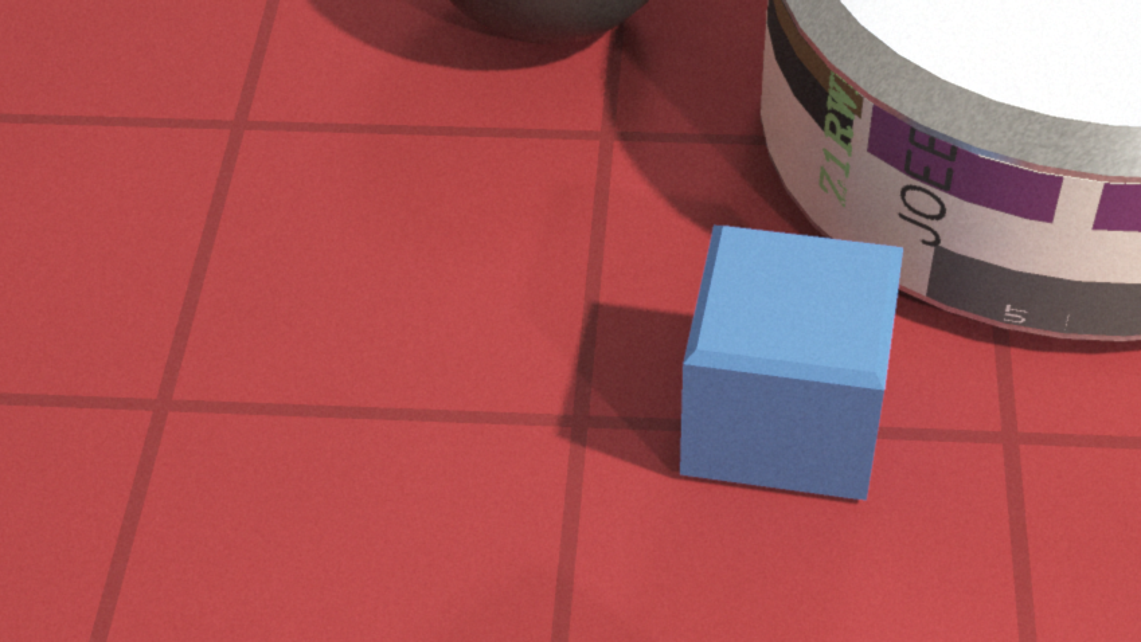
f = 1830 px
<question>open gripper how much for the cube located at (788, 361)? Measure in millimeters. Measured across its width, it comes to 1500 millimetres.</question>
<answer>It looks closer to 22 millimetres, so I'd double-check that 1500 millimetres.</answer>
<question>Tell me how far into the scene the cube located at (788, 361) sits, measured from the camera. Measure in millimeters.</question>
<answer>203 millimetres</answer>
